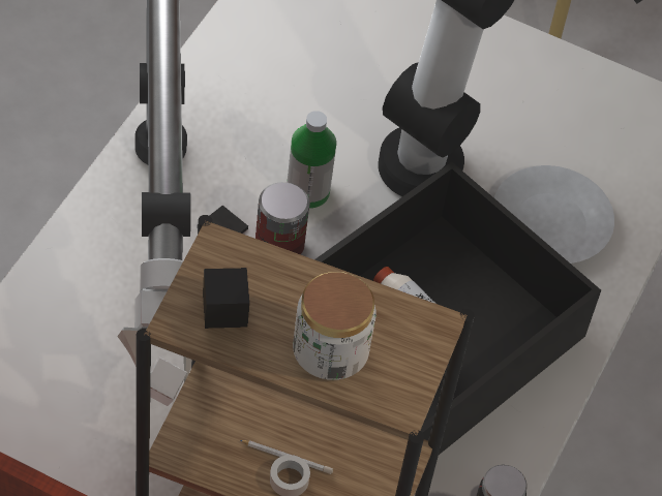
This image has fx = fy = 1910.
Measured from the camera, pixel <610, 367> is 3.66 m away.
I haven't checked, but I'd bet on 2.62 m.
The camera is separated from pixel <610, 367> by 3.66 m.
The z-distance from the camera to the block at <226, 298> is 2.04 m.
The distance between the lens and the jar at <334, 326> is 1.97 m.
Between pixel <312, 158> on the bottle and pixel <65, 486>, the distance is 0.76 m.
